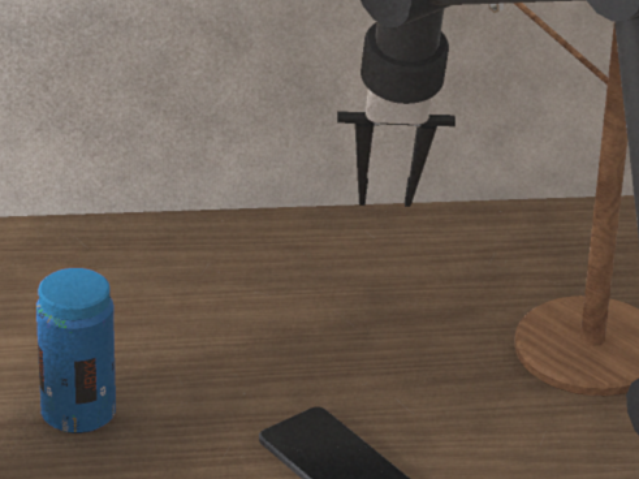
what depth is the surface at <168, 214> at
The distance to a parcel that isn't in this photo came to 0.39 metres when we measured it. 2.42 metres
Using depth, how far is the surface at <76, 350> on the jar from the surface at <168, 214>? 0.37 metres
